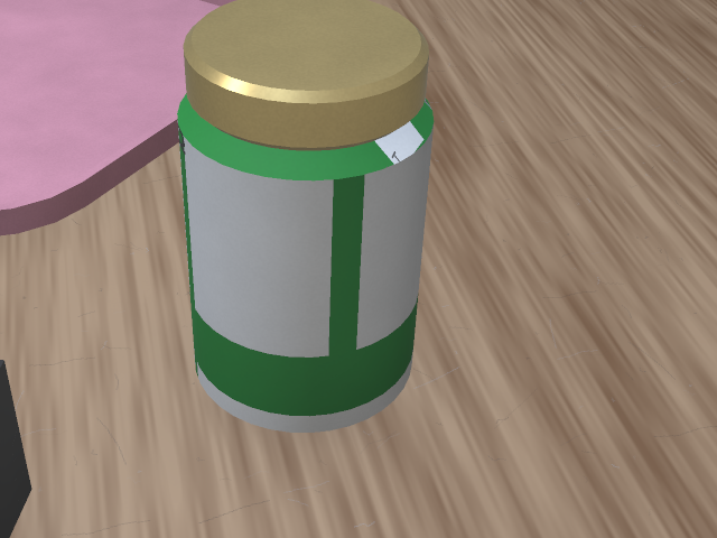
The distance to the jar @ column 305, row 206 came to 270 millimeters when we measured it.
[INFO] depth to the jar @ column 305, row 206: 270 millimeters.
